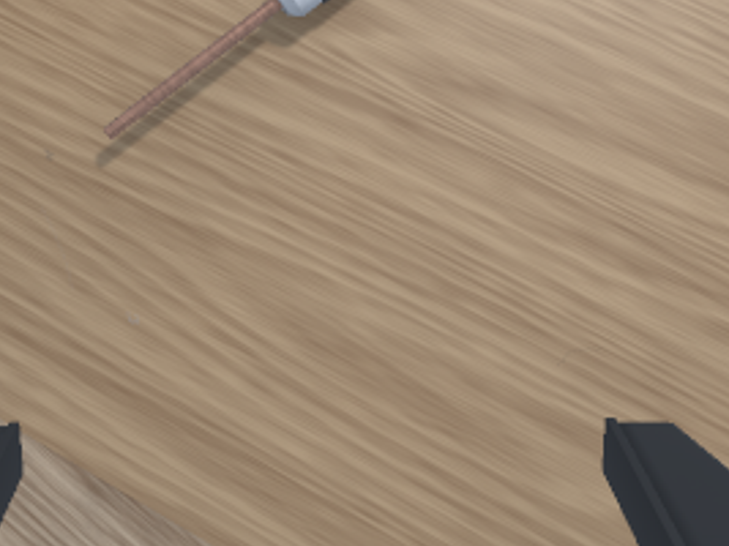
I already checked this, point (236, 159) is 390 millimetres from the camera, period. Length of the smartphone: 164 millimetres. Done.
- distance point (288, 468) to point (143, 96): 125 millimetres
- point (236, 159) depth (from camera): 390 millimetres
